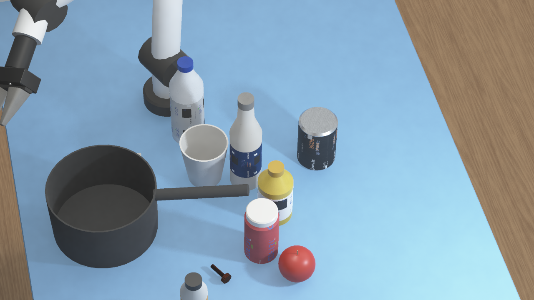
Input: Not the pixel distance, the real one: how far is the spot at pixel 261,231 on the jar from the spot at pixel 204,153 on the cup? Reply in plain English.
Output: The distance from the spot at pixel 261,231 on the jar to the spot at pixel 204,153 on the cup is 28 cm.
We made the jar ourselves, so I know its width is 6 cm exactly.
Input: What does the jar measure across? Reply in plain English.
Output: The true width of the jar is 6 cm.
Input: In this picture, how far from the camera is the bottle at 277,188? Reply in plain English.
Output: The distance between the lens and the bottle at 277,188 is 247 cm.
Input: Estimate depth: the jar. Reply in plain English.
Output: The camera is separated from the jar by 241 cm.
